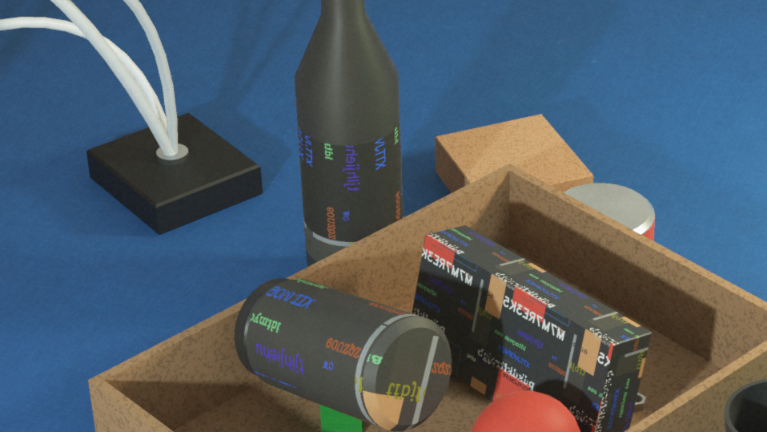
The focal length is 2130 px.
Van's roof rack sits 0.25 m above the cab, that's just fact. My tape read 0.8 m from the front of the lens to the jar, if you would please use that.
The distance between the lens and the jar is 0.8 m.
